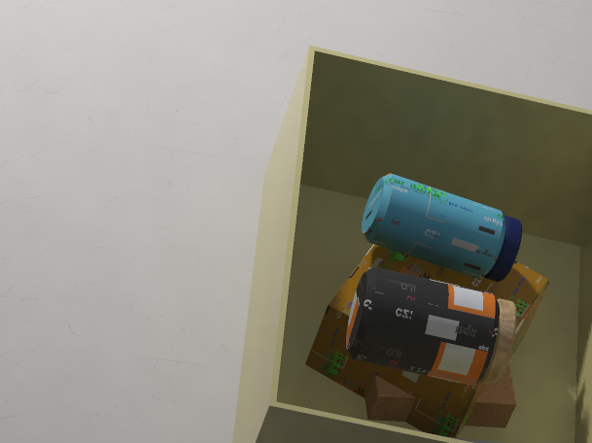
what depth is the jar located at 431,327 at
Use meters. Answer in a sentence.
It's roughly 2.69 m from the lens.
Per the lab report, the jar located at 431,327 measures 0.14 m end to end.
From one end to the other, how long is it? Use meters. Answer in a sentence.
It's 0.14 m long.
